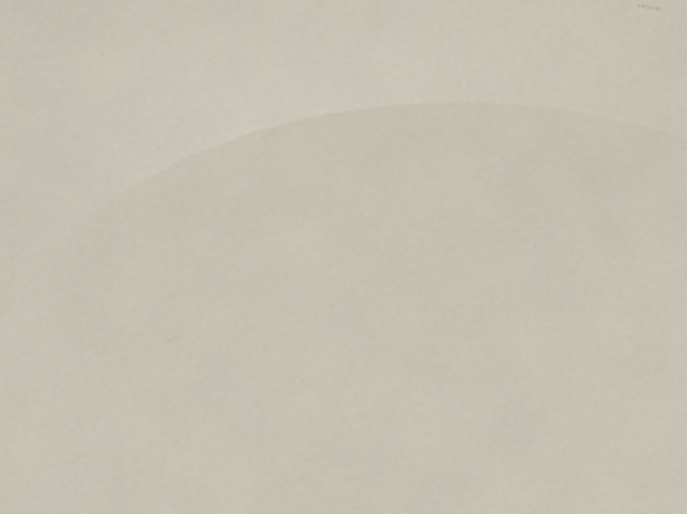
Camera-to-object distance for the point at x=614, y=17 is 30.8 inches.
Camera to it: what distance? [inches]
30.8 inches

